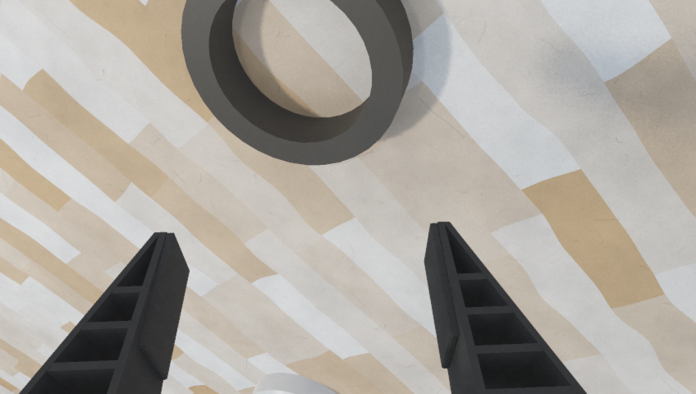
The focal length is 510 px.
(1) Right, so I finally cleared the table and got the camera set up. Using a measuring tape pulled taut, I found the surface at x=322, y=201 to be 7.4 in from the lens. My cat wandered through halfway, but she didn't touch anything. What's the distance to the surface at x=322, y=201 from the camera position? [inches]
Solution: 7.4
